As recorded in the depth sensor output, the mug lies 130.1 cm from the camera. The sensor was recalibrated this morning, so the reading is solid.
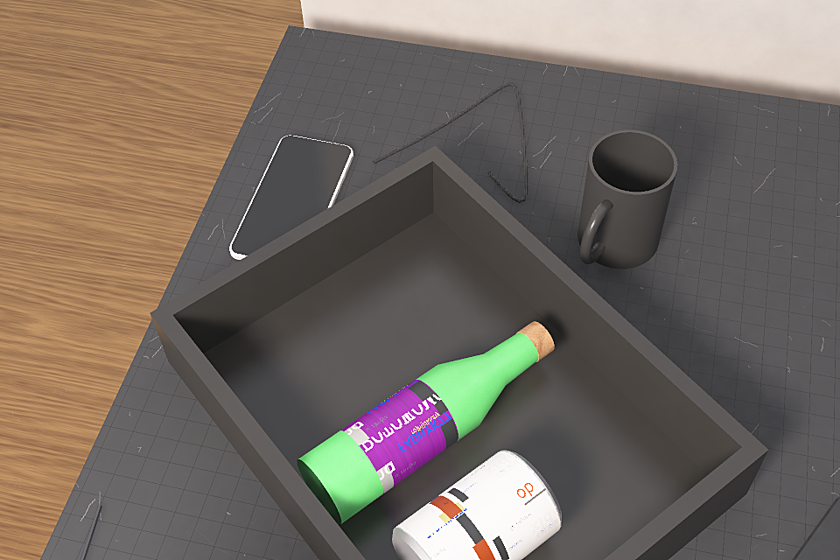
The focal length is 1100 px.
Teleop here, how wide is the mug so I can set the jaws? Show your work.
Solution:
Depth = 130.1 cm (your figure)
Opposite edges: (584, 192), (667, 206)
Size in pixels = √((667 - 584)² + (206 - 192)²) = 84 px
Physical size = depth · size in pixels / focal length = 130.1 · 84 / 1100 = 9.9 cm
